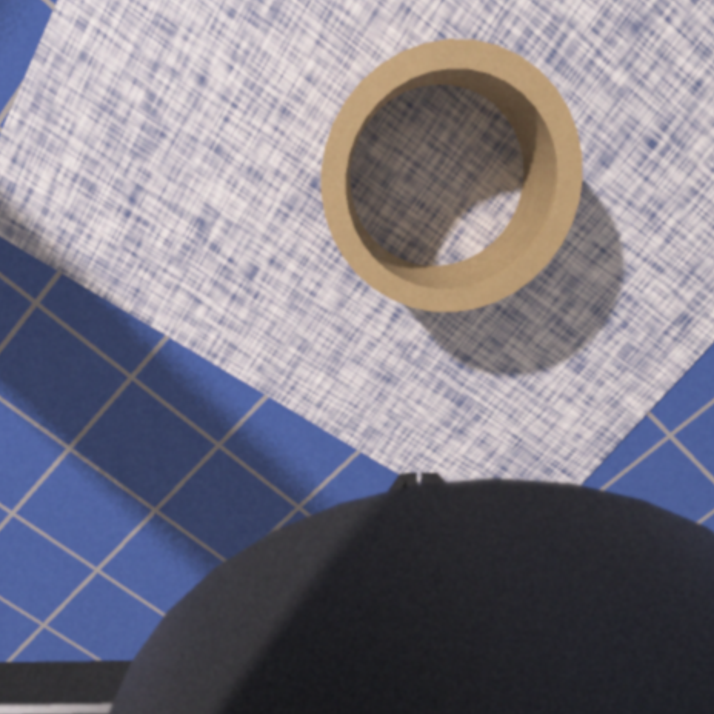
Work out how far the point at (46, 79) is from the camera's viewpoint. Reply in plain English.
I'd estimate 0.237 m.
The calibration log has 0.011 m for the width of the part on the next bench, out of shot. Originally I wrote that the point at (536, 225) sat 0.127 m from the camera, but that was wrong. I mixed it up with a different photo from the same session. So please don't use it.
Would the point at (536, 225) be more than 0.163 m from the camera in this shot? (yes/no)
yes
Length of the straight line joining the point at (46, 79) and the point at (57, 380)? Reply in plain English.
Around 0.137 m, point to point.
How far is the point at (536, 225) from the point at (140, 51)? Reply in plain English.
I get 0.175 m.
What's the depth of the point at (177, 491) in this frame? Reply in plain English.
Its depth is about 0.306 m.
